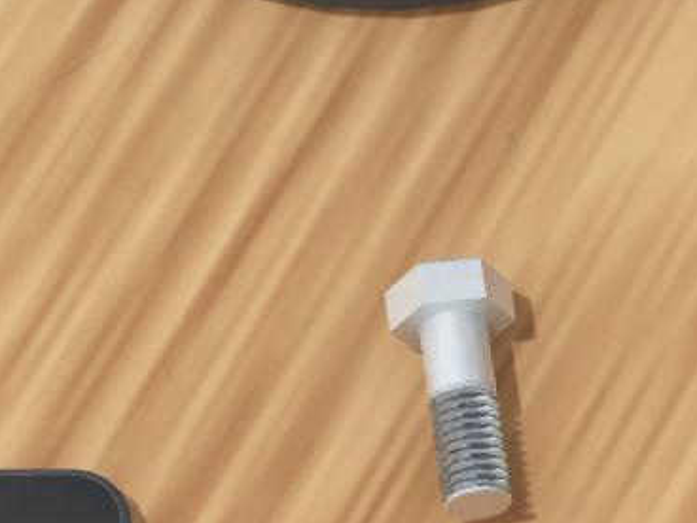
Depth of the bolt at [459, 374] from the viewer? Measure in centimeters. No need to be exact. 83
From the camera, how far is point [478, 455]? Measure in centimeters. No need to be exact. 82
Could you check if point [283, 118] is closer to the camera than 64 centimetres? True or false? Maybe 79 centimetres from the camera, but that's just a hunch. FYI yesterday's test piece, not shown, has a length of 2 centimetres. False.
